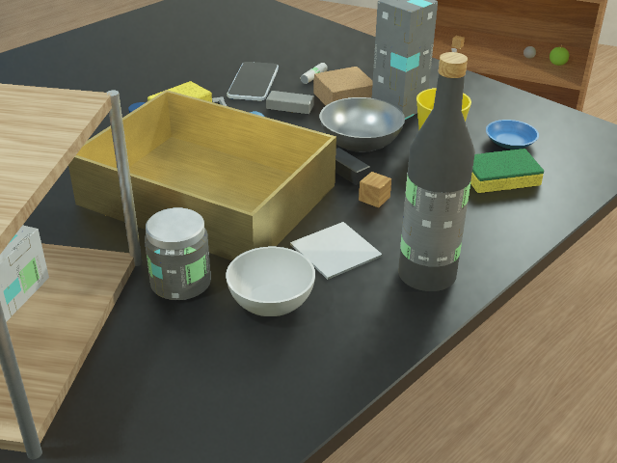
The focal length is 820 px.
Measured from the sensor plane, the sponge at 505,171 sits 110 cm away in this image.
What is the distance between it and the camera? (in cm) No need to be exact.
110
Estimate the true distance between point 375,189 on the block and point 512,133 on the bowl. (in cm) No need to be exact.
29
